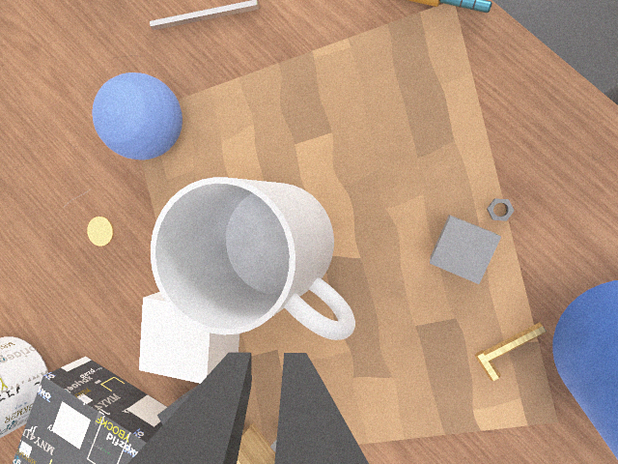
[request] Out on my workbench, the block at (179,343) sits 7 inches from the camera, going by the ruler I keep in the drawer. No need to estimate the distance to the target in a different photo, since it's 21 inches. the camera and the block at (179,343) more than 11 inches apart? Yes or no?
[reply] no
